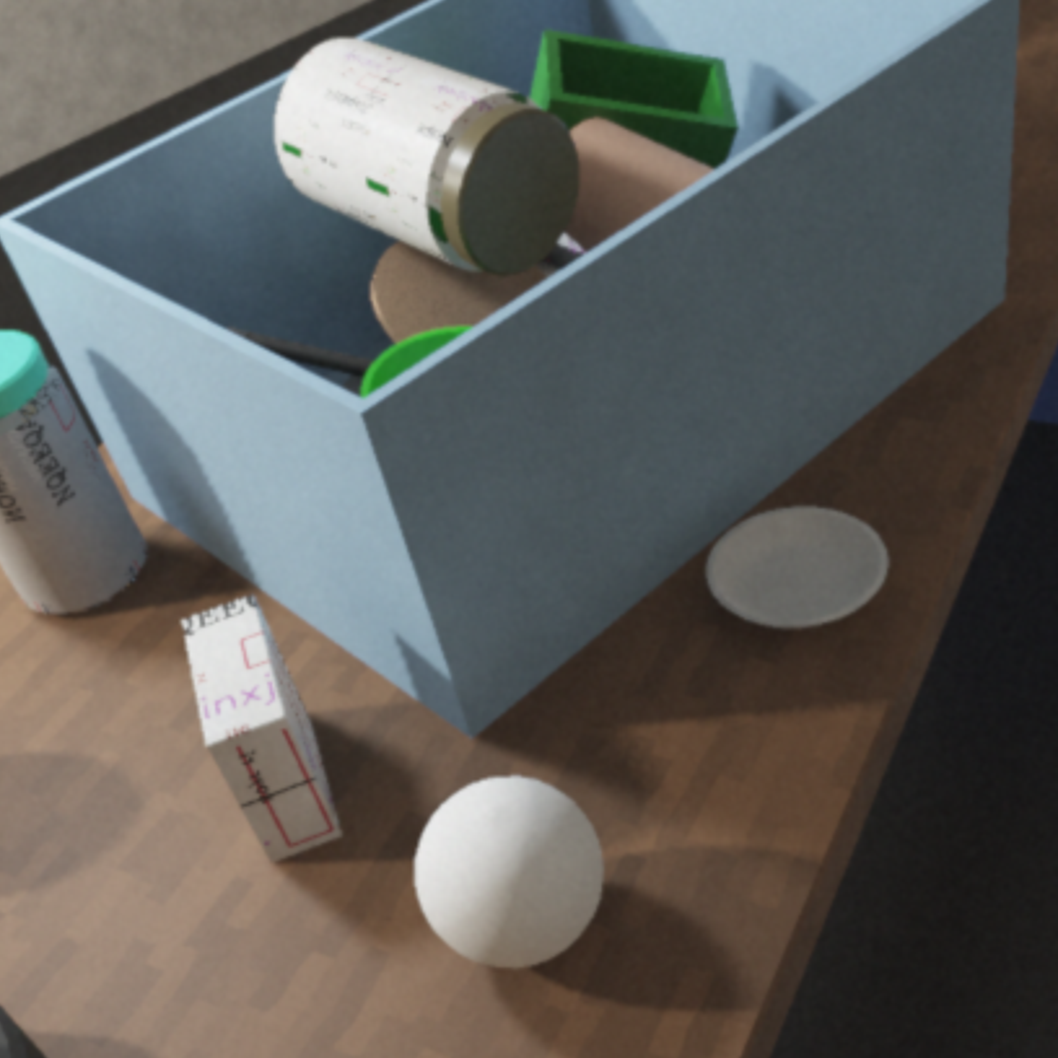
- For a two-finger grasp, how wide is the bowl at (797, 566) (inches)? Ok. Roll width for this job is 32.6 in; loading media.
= 3
